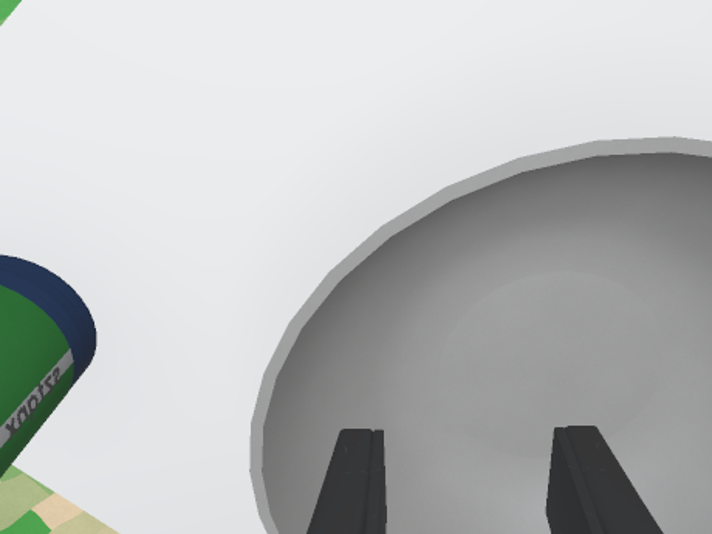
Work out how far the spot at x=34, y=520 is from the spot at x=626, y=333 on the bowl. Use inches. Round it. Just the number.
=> 9
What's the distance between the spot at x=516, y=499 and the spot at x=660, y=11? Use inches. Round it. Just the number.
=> 6
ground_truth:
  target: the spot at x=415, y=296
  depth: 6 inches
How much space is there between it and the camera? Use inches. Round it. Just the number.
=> 6
